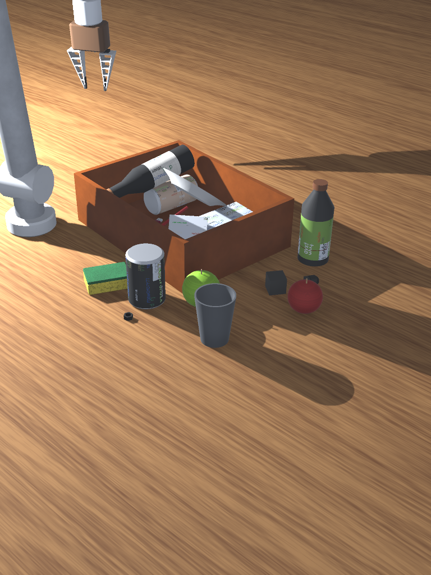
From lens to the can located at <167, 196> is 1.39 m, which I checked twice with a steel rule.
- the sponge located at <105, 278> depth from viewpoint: 1.19 m
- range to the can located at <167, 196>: 1.39 m
